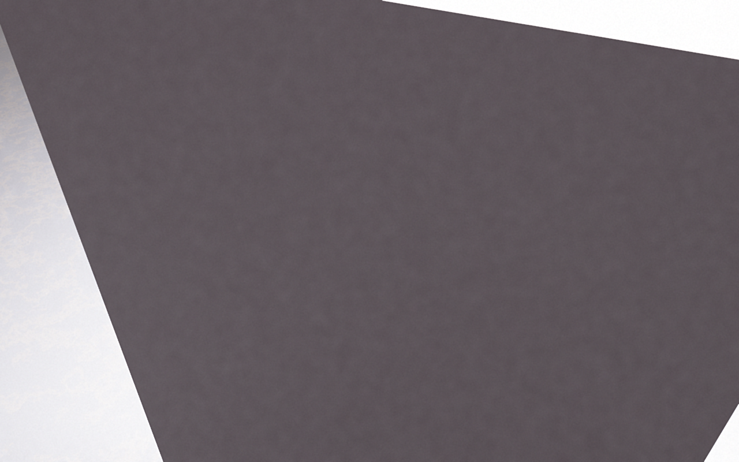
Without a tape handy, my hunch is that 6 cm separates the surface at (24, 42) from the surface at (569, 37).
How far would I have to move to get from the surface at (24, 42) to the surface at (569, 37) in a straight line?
roughly 18.3 cm
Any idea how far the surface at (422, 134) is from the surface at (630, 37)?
roughly 5.6 cm
